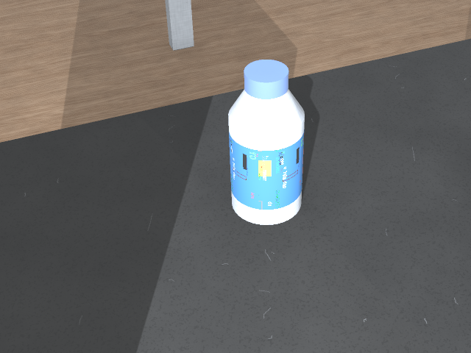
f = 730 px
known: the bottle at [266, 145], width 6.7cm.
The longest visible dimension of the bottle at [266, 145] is 15.8cm.
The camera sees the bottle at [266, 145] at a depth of 63.7cm.
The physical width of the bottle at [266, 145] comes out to 6.7cm.
